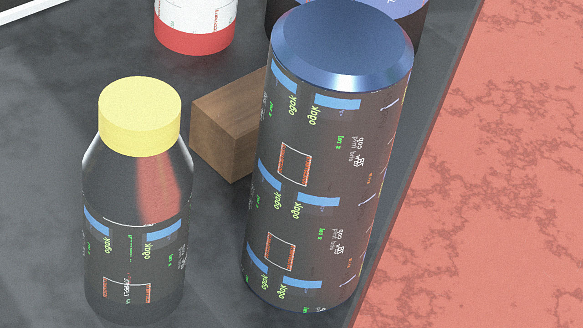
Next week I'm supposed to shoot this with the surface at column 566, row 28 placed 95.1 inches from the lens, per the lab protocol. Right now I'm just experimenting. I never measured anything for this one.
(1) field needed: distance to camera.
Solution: around 78.1 inches
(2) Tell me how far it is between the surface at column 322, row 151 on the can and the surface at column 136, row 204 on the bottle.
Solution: around 2.8 inches
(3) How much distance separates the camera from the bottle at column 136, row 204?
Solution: around 16.4 inches
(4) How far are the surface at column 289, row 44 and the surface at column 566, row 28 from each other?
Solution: around 65.8 inches
